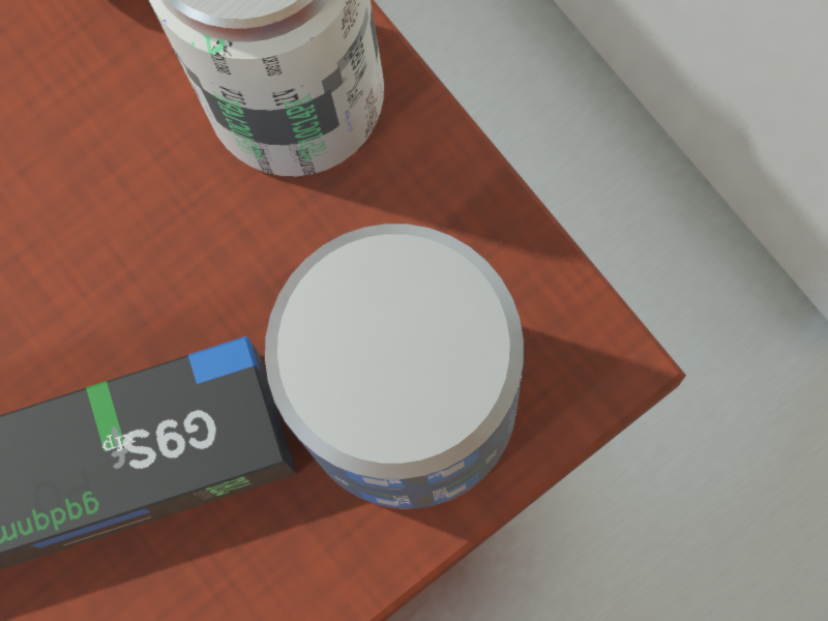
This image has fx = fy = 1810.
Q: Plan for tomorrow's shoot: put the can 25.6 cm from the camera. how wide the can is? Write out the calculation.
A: Distance ~ 51.4 cm
Edges: (302, 442), (502, 282)
Span in the image = sqrt((502 - 302)**2 + (442 - 282)**2) = 256 px
Actual span = distance * span in the image / focal length = 51.4 * 256 / 1810 = 7.3 cm
